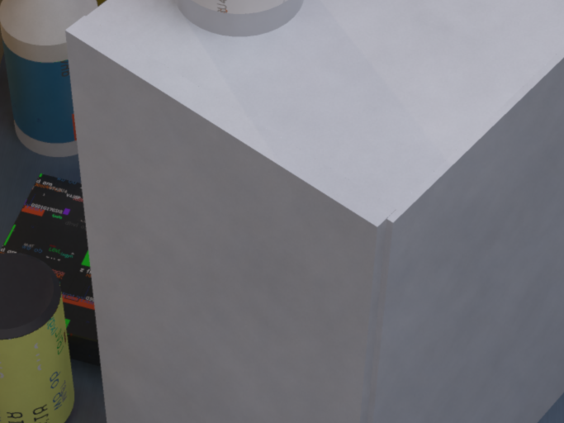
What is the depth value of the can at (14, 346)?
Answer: Relative to the camera, the can at (14, 346) sits at a depth of 107 cm.
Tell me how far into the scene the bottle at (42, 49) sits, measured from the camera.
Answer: Seen from the camera, the bottle at (42, 49) lies at a depth of 123 cm.
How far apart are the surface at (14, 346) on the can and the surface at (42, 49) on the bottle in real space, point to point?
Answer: A straight line from the surface at (14, 346) on the can to the surface at (42, 49) on the bottle would be 25.1 cm long.
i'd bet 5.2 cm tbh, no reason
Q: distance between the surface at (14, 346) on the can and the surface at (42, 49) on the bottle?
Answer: Taking depth into account, the surface at (14, 346) on the can and the surface at (42, 49) on the bottle are 25.1 cm apart.
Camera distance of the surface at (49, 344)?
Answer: The camera depth at the surface at (49, 344) is 108.9 cm.
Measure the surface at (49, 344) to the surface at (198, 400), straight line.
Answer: A string stretched from the surface at (49, 344) to the surface at (198, 400) would measure 13.5 cm.
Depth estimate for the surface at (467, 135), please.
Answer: Seen from the camera, the surface at (467, 135) lies at a depth of 80.7 cm.
